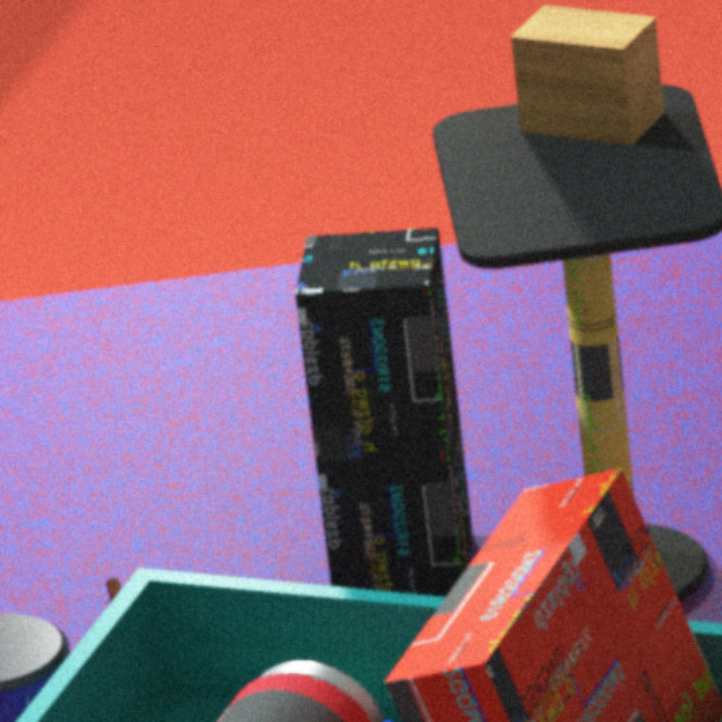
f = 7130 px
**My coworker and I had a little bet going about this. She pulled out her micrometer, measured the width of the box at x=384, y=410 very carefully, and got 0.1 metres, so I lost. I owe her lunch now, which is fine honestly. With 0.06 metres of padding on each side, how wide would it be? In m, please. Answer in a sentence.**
Going by the figure you gave, it's 0.22 metres.

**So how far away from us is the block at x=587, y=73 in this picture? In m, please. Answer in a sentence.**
The distance between the lens and the block at x=587, y=73 is 4.72 metres.

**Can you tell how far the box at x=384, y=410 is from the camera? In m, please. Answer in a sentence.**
The box at x=384, y=410 sits 4.8 metres from the camera.

